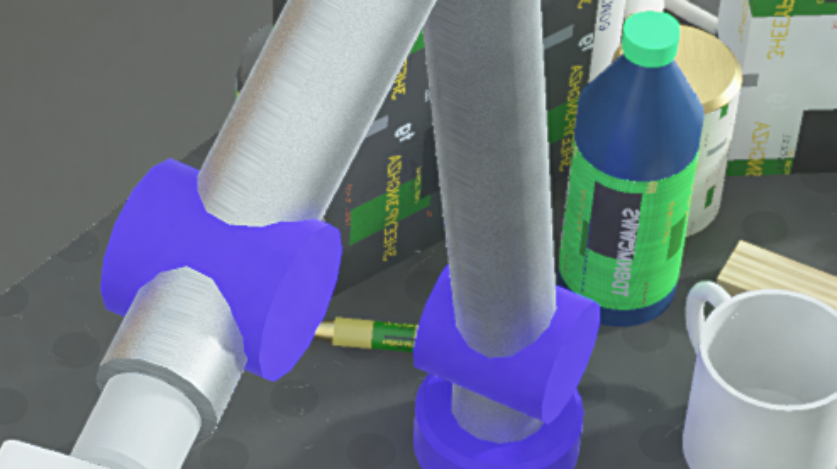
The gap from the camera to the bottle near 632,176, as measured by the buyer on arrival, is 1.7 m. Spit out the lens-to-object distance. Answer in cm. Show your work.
Depth ≈ 170.0 cm (from the question)
There's nothing to calculate: the depth is 170.0 cm.
